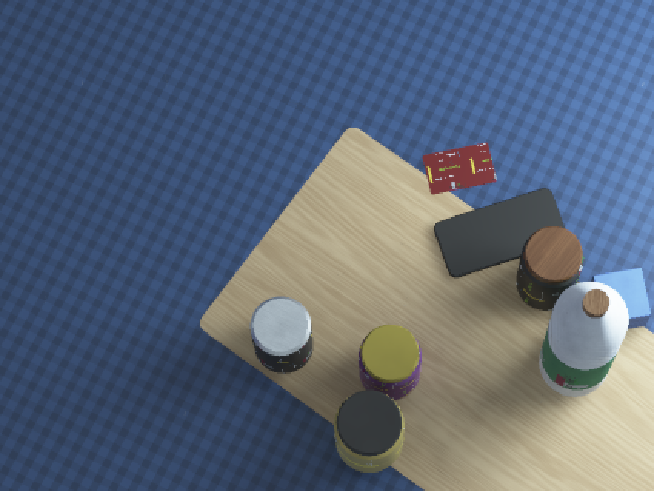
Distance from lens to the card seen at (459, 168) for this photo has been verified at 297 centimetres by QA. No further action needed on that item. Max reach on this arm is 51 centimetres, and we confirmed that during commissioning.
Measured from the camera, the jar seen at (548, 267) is 279 centimetres away.
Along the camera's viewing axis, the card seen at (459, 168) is 297 centimetres out.
